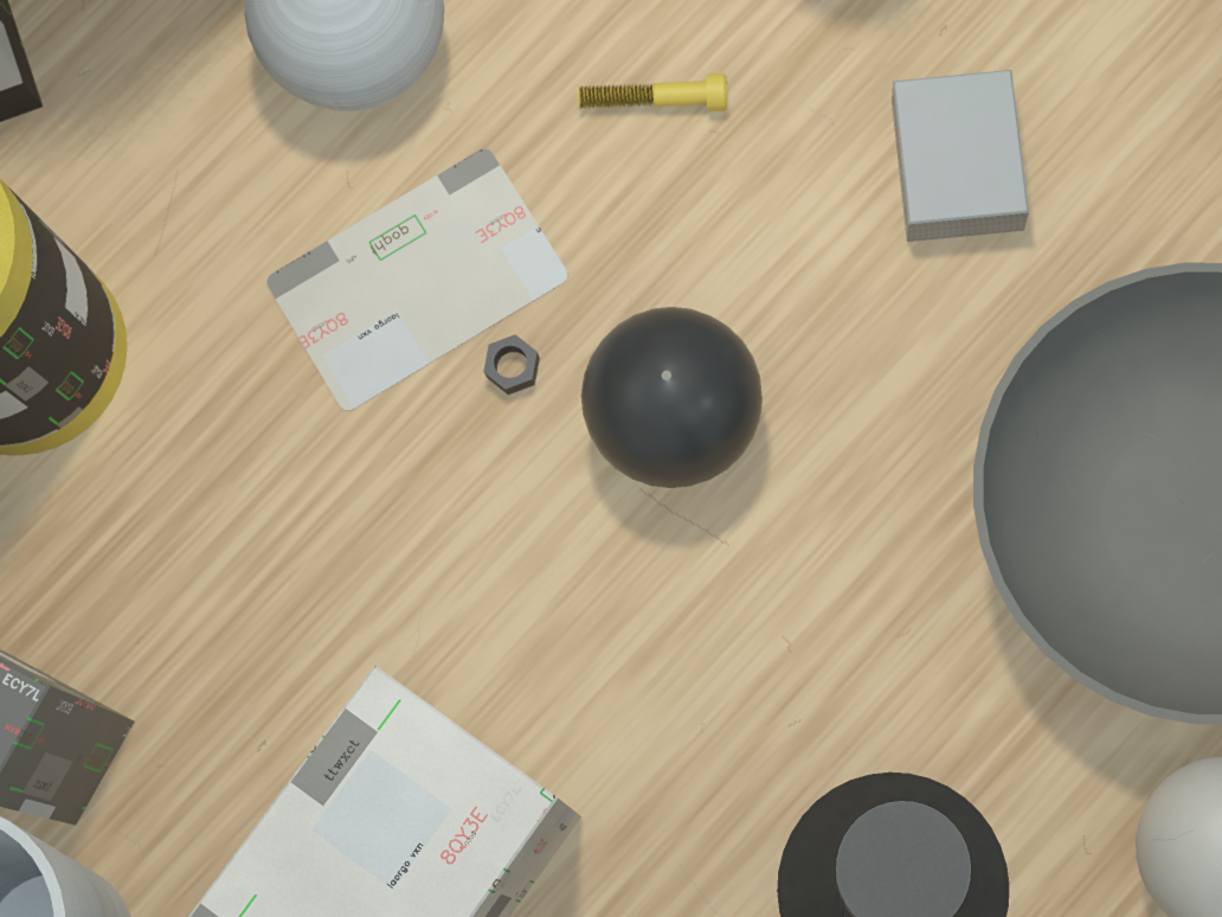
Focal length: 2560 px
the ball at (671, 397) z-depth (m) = 0.77
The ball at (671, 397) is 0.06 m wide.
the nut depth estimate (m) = 0.9
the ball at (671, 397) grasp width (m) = 0.06
